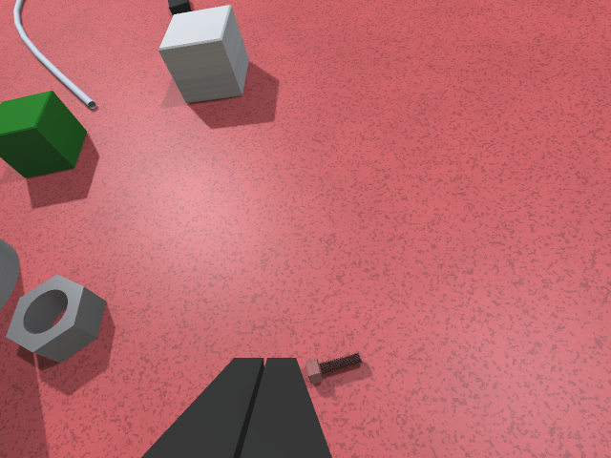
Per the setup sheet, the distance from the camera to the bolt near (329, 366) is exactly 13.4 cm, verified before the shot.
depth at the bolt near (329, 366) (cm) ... 13.4
